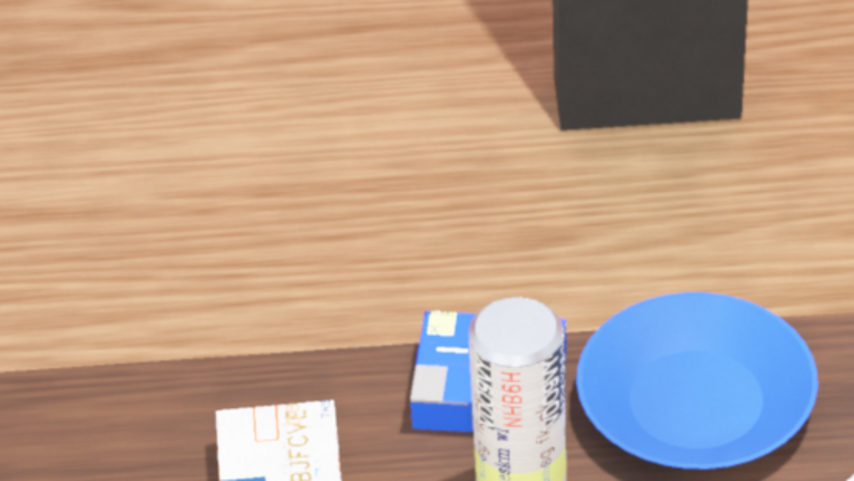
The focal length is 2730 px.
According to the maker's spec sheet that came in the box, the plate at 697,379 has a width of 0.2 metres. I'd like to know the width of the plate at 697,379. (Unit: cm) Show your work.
Physical size ≈ 20.0 cm (given)
Answer: 20.0 cm
